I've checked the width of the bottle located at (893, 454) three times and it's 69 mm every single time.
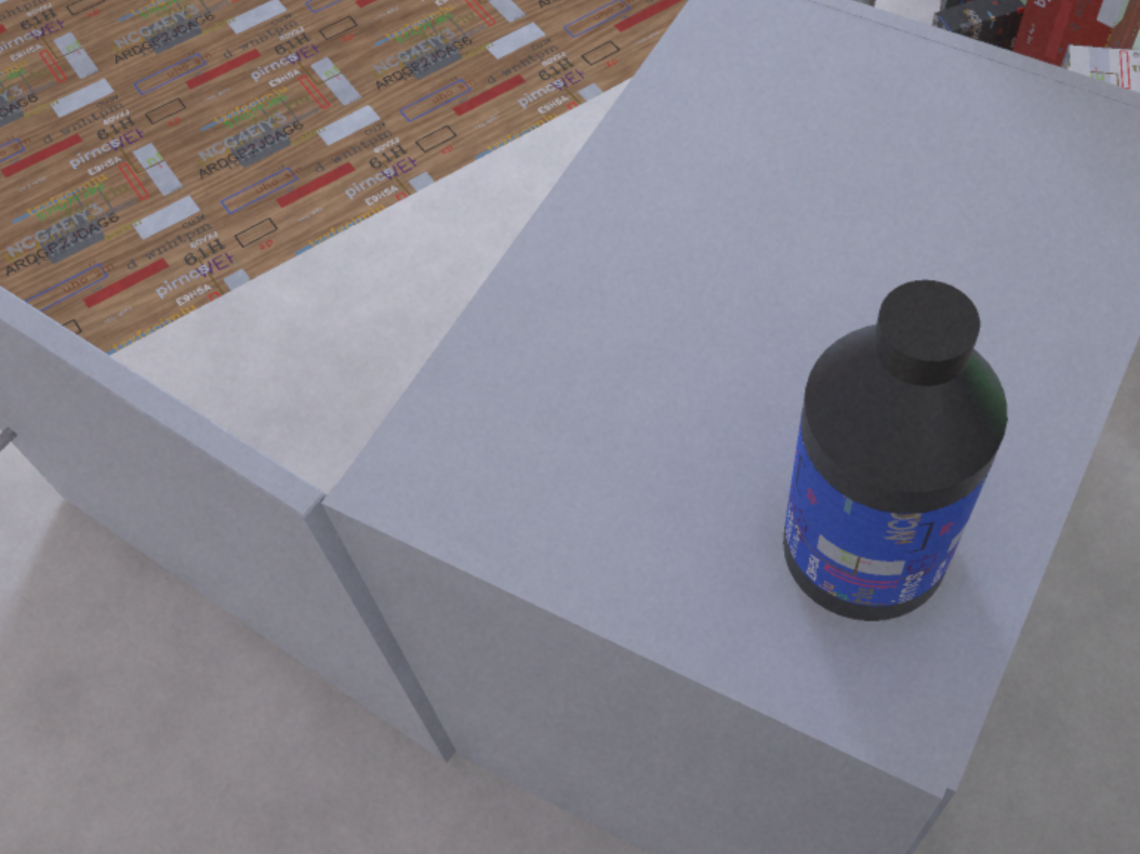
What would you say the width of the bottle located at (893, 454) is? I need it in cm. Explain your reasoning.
True size ≈ 6.9 cm (from the question)
No estimate is needed, so the answer is 6.9 cm.
